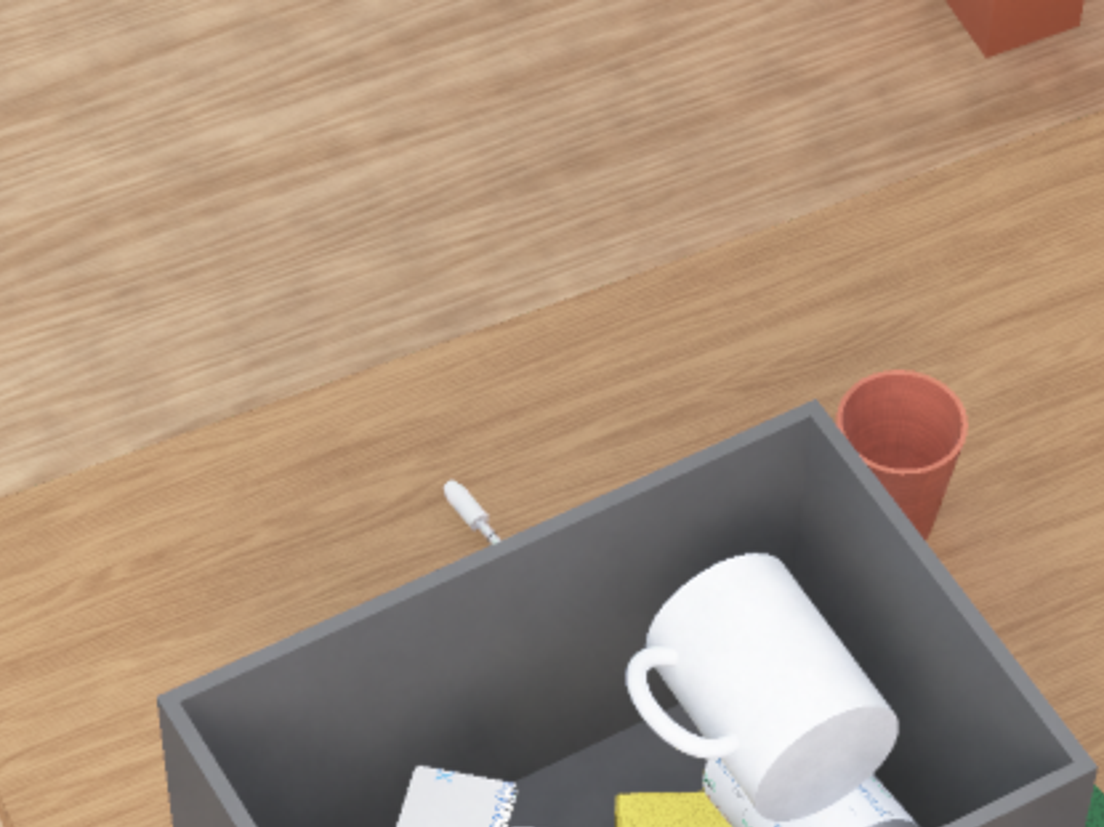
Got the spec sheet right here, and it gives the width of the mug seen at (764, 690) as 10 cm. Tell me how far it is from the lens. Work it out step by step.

Actual span = 10.0 cm (as stated)
Endpoints: (677, 593), (834, 802)
Span in pixels = √((834 − 677)² + (802 − 593)²) = 261 px
Focal length ≈ 4010 px
Depth = focal length × actual span ÷ span in pixels = 4010 × 10.0 ÷ 261 = 153.6 cm
